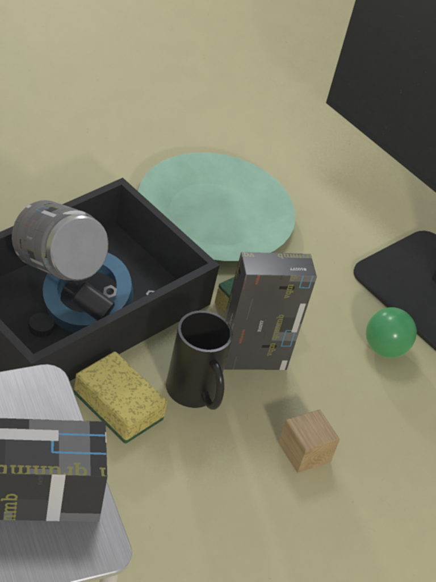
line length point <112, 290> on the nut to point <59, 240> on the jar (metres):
0.117
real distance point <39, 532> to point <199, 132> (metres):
0.866
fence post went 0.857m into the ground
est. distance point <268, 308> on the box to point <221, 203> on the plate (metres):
0.331
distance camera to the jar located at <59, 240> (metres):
1.467
